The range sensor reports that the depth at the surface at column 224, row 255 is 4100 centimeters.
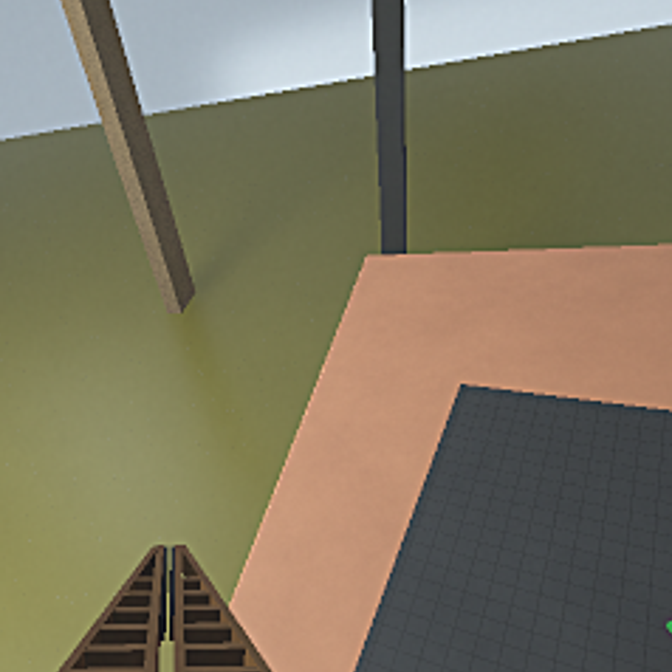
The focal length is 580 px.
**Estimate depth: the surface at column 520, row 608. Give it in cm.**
41.3 centimeters

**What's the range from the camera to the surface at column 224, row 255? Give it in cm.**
It looks closer to 278.7 centimeters, so I'd double-check that 4100 centimeters.

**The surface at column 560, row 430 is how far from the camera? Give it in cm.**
54.7 centimeters

